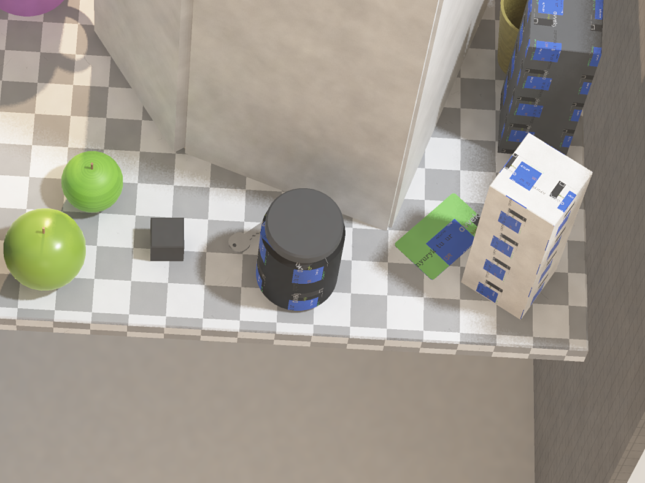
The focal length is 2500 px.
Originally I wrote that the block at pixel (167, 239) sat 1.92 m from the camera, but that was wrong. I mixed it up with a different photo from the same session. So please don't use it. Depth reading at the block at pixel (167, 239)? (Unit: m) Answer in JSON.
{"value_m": 2.42}
